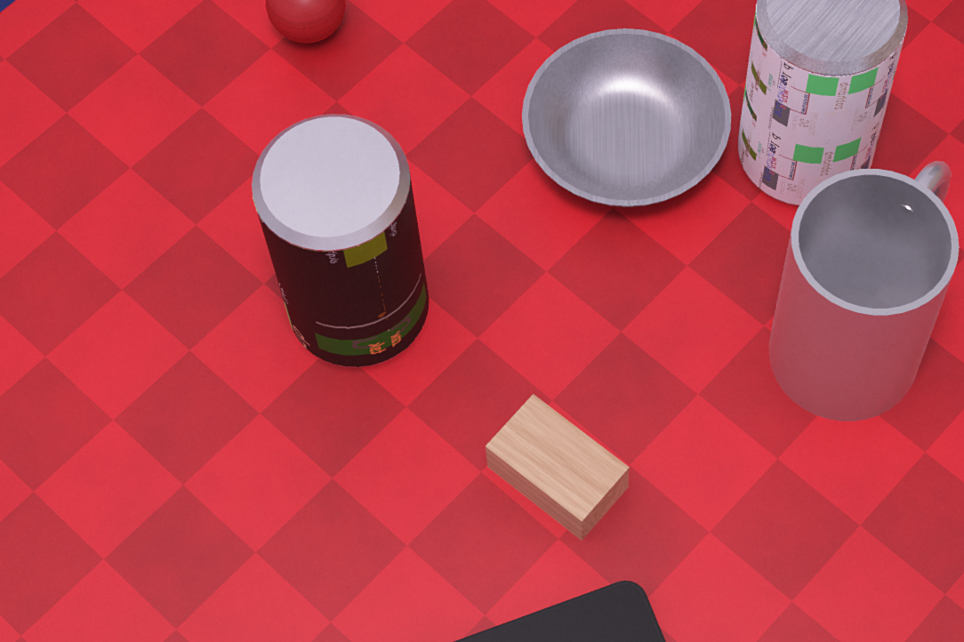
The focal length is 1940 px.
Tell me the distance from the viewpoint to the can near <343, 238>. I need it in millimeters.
About 794 mm

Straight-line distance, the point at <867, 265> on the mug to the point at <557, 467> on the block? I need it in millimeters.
About 172 mm

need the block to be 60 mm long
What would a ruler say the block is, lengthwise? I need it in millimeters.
About 58 mm

